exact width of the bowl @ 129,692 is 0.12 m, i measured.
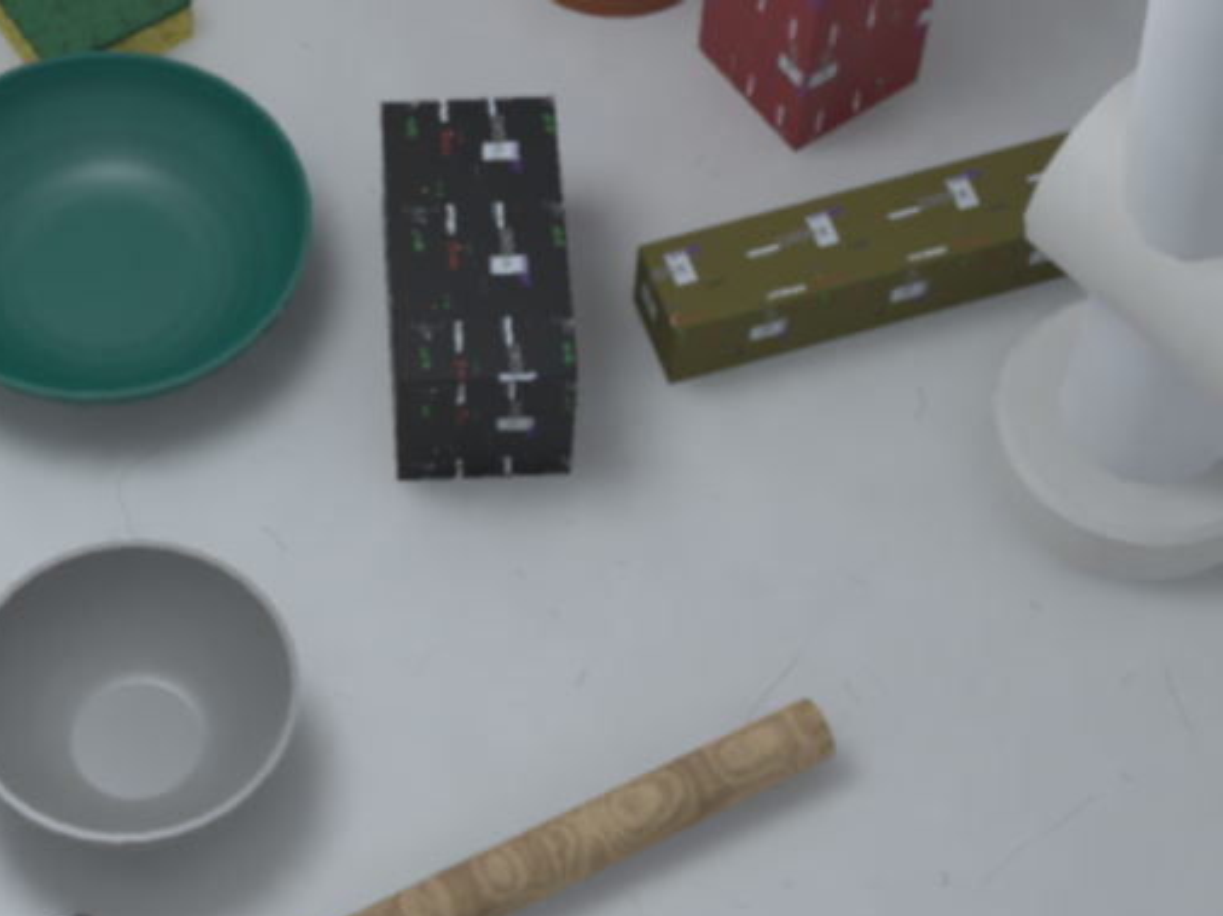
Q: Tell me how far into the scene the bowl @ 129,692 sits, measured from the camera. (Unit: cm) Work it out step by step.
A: Physical span = 12.0 cm (given)
Endpoints: (13, 809), (246, 576)
Span in pixels = √((246 - 13)² + (809 - 576)²) = 330 px
Focal length ≈ 3610 px
Distance from the camera = focal length · physical span / span in pixels = 3610 · 12.0 / 330 = 131.3 cm
